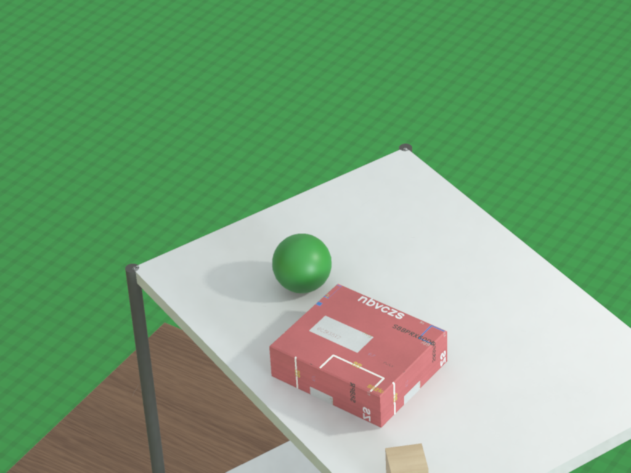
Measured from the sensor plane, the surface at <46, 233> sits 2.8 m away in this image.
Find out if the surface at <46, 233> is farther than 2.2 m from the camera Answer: Yes.
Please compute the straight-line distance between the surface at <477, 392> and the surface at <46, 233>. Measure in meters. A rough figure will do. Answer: 1.8 m.
